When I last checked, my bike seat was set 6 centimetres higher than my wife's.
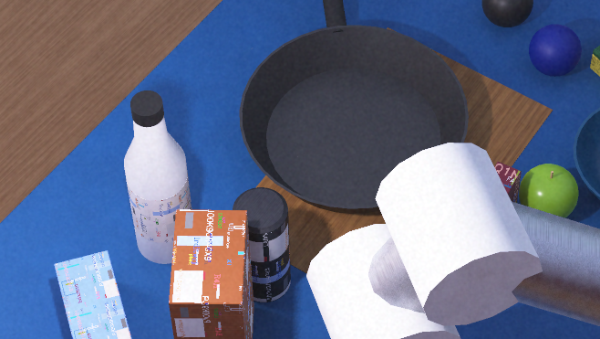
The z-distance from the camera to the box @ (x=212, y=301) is 157 centimetres.
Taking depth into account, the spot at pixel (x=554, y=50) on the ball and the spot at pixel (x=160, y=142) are 47 centimetres apart.
